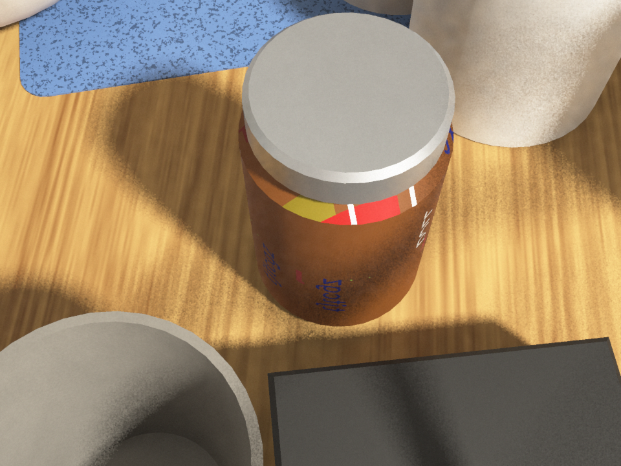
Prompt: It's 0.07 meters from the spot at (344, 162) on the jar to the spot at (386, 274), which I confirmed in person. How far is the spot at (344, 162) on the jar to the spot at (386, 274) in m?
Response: 0.07

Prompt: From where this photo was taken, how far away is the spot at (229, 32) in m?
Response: 0.4

